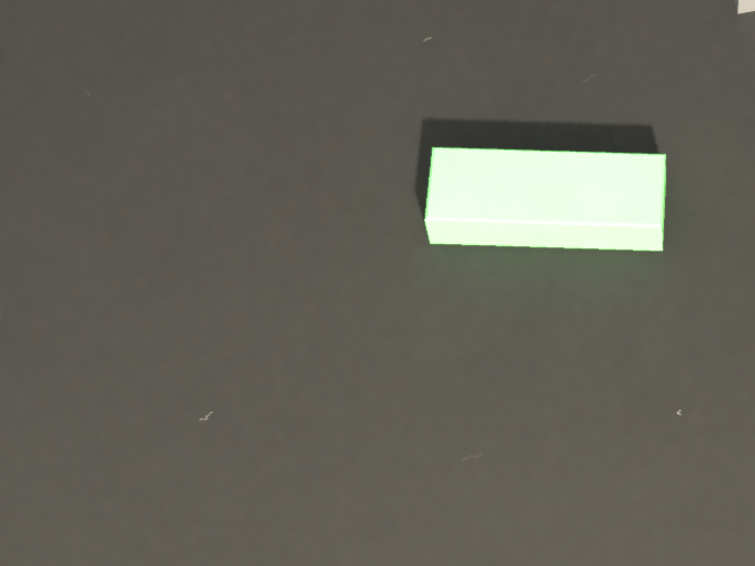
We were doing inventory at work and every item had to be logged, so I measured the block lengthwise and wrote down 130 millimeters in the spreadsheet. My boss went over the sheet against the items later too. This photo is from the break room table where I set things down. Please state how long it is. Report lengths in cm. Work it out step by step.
Physical span ≈ 13.0 cm (from the question)
There's nothing to calculate: the length is 13.0 cm.
